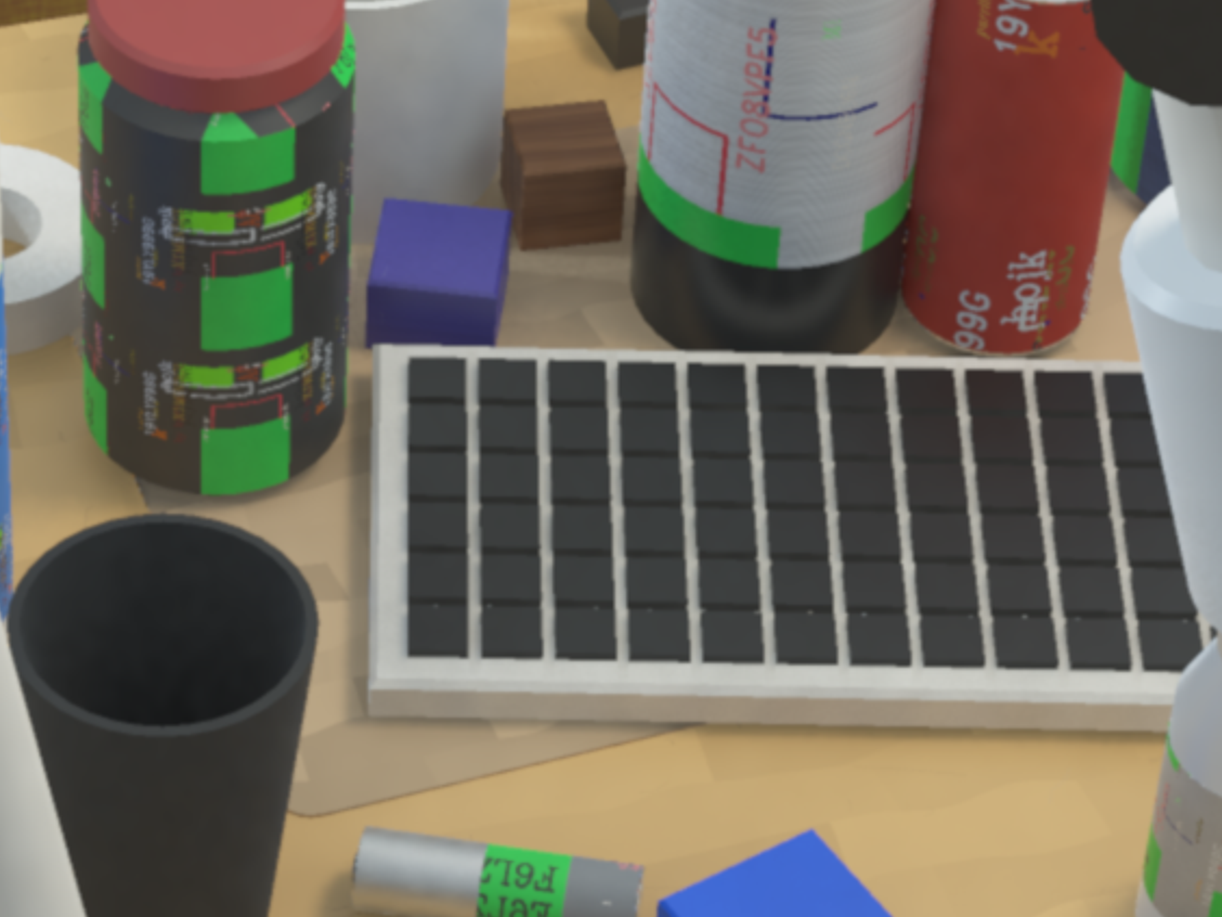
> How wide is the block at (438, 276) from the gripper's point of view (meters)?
about 0.04 m
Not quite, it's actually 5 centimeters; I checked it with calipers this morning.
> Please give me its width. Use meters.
0.05 m
